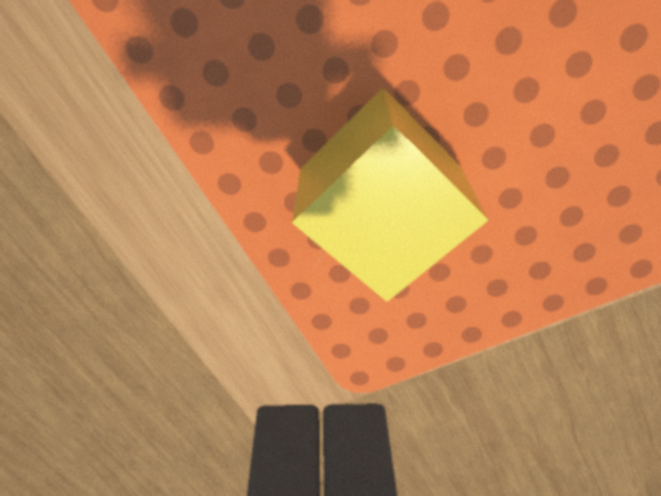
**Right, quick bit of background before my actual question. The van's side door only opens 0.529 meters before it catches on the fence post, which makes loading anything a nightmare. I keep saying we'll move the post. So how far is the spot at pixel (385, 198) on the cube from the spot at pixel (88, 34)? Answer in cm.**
They're about 12.9 cm apart.

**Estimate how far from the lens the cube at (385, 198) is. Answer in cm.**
Around 19.4 cm.

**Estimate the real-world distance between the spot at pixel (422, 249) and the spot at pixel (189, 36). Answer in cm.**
roughly 11.9 cm

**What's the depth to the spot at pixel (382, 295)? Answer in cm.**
It's 21.4 cm away.

